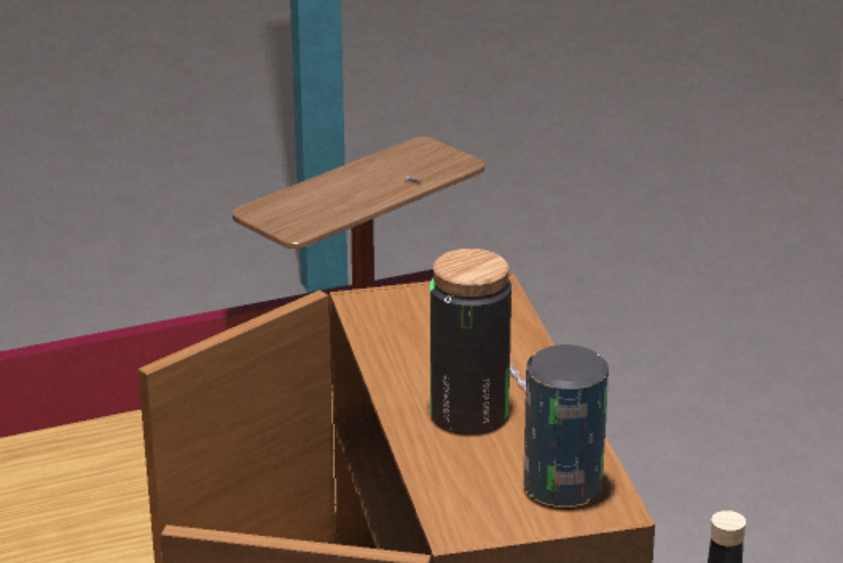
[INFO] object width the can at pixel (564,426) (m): 0.06
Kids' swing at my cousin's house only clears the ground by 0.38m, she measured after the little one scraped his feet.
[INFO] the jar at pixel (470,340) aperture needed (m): 0.07
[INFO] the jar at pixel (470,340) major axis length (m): 0.16
